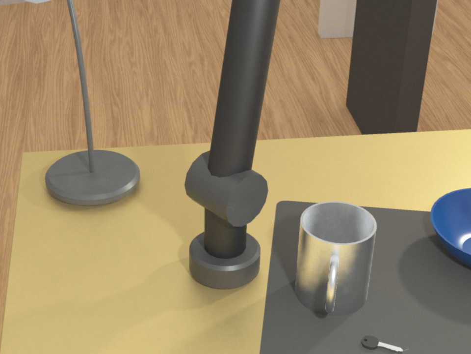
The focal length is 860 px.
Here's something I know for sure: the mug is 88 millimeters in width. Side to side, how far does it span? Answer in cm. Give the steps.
Real size ≈ 8.8 cm (as stated)
So the width is 8.8 cm.
